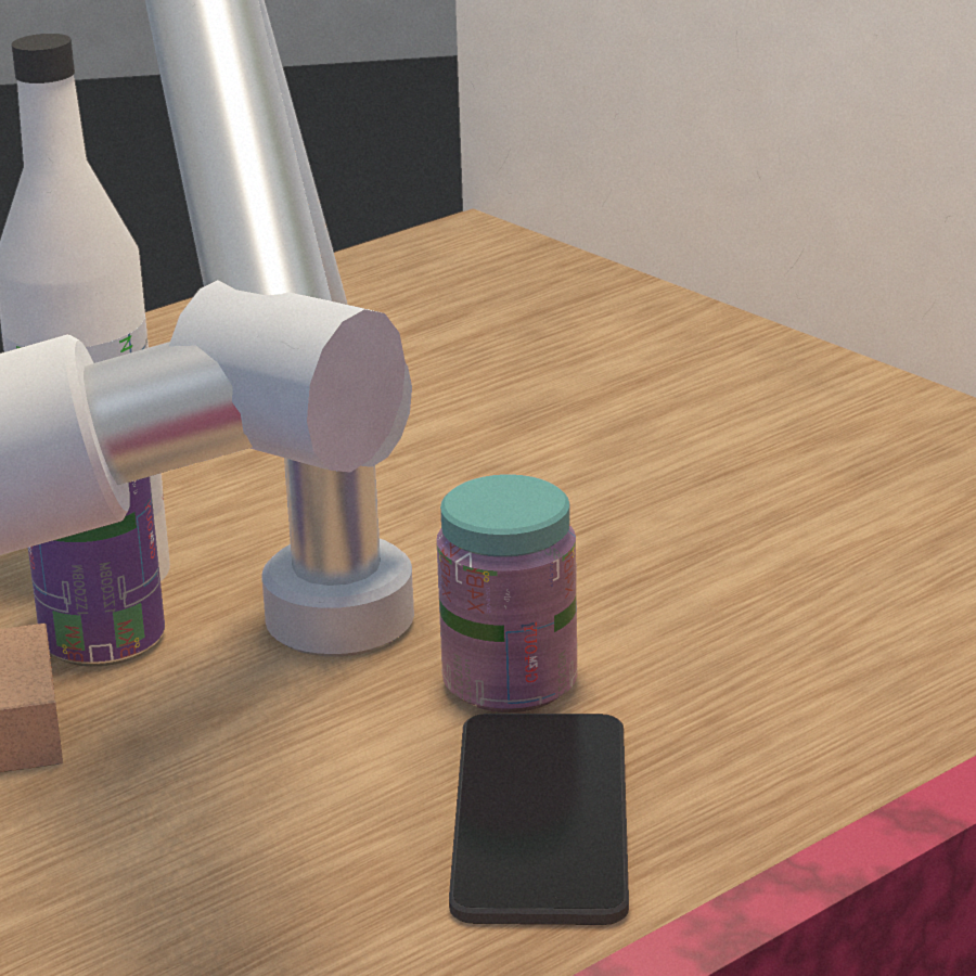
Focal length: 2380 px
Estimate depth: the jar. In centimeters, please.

~113.2 cm

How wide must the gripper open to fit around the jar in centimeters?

~6.6 cm

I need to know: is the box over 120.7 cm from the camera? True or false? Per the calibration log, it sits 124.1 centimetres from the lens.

True

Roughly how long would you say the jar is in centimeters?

~12.5 cm

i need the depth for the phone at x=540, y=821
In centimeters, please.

~116.6 cm

